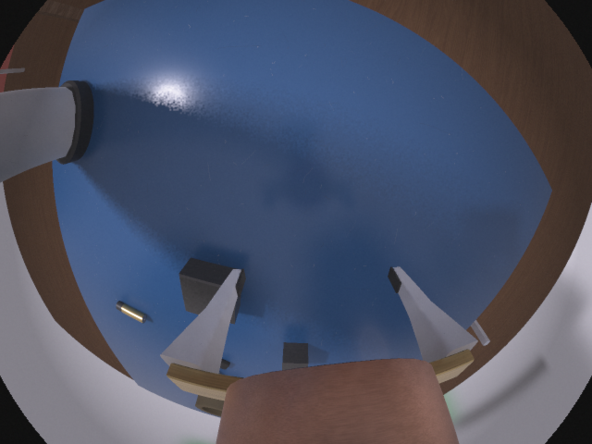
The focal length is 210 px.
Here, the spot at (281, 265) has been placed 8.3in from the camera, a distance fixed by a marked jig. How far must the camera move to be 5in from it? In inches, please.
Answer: 3.3in
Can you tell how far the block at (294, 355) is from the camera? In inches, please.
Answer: 9.8in
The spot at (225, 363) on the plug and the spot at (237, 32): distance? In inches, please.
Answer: 18in
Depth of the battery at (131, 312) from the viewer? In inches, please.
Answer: 9.8in
